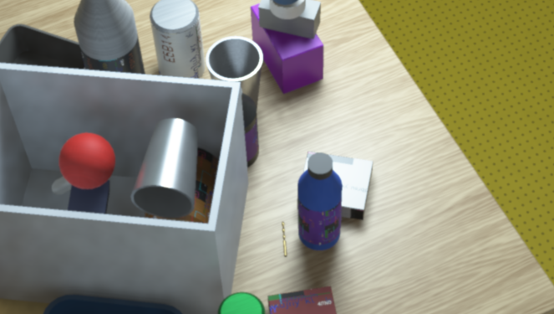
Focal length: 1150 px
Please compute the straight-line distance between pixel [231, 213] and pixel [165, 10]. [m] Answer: 0.32
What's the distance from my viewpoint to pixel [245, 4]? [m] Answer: 1.69
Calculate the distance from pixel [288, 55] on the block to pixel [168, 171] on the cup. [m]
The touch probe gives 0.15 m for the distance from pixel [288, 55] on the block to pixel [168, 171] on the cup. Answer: 0.15
